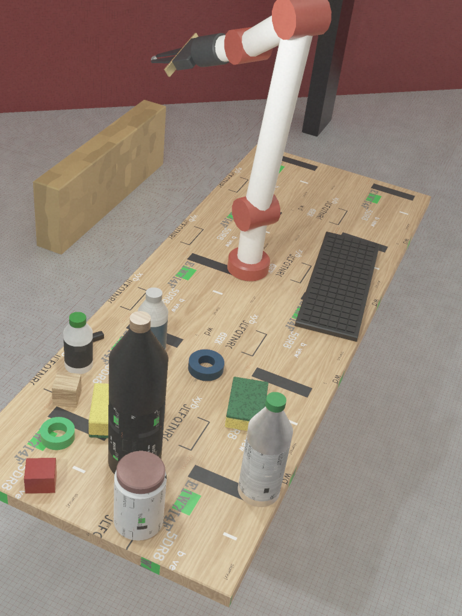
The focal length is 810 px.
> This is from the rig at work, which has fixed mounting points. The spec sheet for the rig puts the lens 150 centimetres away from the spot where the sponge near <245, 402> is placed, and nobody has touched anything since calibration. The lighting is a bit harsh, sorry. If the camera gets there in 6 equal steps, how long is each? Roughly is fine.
25 centimetres.
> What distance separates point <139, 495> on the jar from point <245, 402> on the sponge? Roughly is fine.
35 centimetres.
